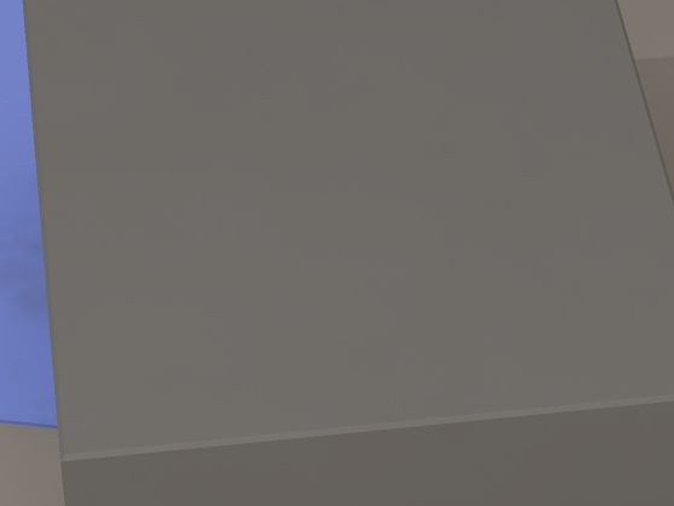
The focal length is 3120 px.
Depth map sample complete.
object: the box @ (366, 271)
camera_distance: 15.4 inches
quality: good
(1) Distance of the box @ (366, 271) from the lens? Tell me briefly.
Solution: Depth: 15.4 inches.
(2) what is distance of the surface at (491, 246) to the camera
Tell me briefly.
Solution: The camera is 15.5 inches from the surface at (491, 246).
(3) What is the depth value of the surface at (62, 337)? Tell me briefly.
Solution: 15.1 inches.
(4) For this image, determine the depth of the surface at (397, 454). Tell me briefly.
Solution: Depth: 14.8 inches.
